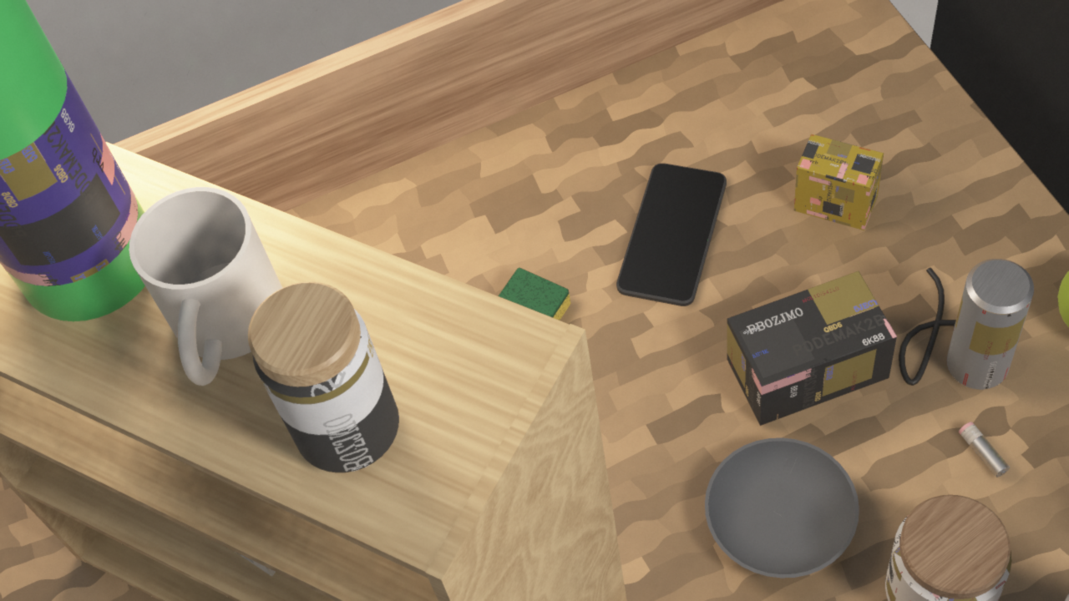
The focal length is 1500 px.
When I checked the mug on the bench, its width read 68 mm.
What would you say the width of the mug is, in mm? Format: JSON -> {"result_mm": 68}
